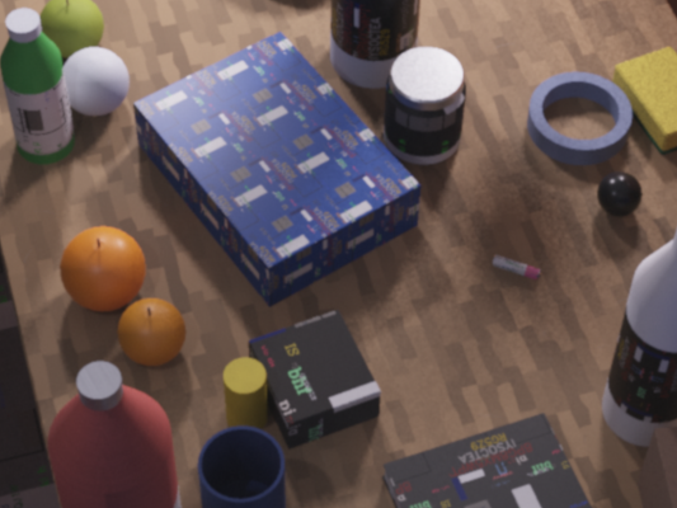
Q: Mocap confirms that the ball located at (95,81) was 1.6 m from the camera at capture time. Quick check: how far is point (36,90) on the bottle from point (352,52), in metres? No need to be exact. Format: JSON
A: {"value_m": 0.3}
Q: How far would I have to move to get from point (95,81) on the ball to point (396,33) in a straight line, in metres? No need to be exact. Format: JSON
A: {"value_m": 0.3}
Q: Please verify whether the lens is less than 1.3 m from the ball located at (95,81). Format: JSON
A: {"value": false}
